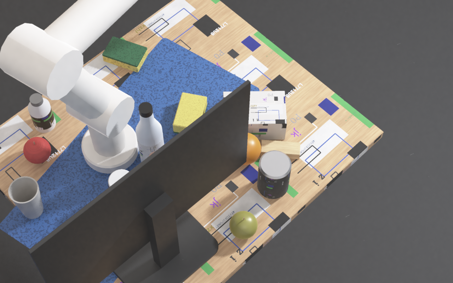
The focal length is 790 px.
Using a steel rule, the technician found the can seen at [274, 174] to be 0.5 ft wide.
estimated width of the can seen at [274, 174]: 0.5 ft
